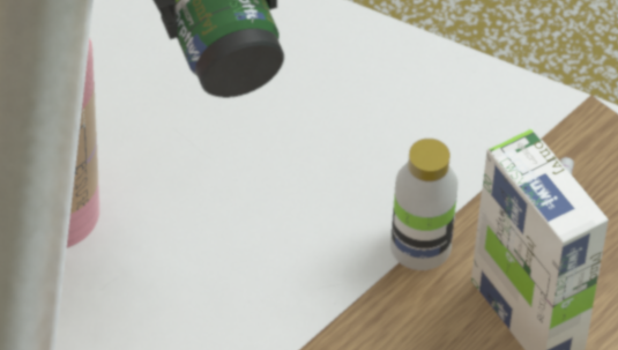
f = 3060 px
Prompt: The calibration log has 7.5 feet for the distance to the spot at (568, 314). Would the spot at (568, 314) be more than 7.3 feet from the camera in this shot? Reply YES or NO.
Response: YES

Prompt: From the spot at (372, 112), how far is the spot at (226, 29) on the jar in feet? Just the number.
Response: 1

